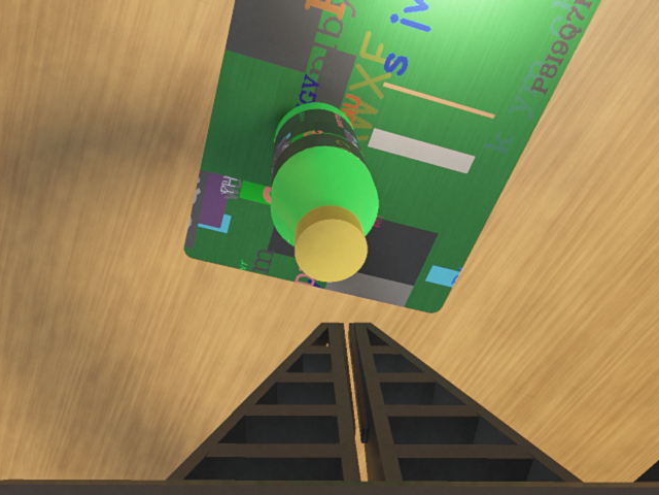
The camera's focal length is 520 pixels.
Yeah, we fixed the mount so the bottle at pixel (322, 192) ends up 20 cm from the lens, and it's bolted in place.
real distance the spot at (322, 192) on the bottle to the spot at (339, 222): 2 cm.
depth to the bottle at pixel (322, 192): 20 cm.
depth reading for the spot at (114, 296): 34 cm.
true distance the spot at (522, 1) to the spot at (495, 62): 3 cm.
